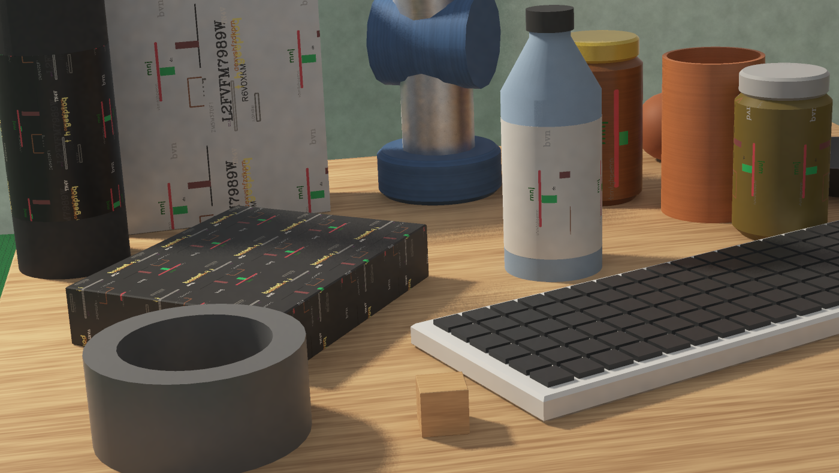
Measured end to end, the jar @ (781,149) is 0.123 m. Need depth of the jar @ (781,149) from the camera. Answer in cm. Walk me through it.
True size ≈ 12.3 cm (from the question)
Edge pixels: (780, 234), (784, 63)
Apparent size = √((784 − 780)² + (234 − 63)²) = 171 px
Focal length ≈ 1440 px
Depth = focal length × true size / apparent size = 1440 × 12.3 / 171 = 103.6 cm
